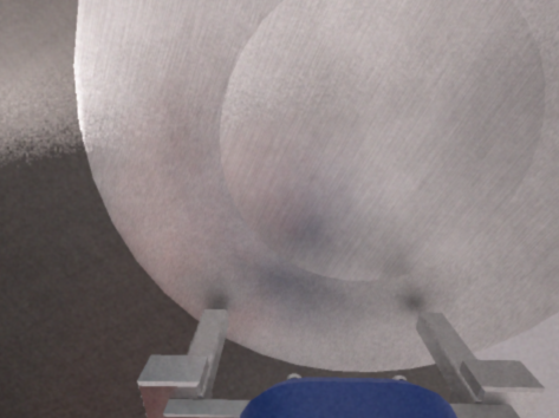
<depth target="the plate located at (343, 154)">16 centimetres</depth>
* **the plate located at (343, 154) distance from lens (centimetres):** 16
